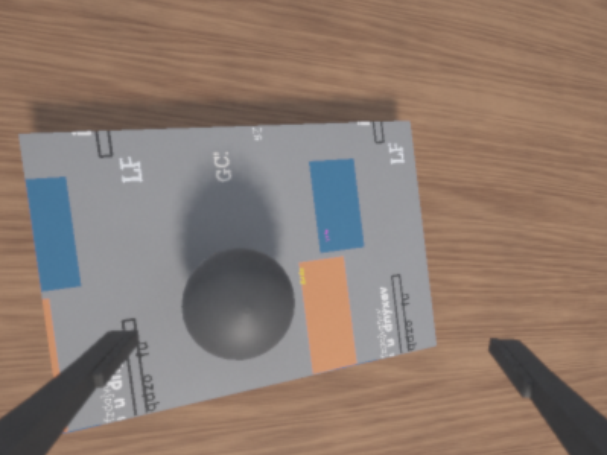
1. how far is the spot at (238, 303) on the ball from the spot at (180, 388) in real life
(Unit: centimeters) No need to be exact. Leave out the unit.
8
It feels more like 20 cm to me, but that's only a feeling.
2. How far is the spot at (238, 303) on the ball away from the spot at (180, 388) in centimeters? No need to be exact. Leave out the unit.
8
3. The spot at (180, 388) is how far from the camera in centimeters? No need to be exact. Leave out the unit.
22
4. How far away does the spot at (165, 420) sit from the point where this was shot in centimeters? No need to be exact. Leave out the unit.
23
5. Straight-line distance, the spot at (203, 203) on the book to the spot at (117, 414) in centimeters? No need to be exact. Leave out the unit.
12
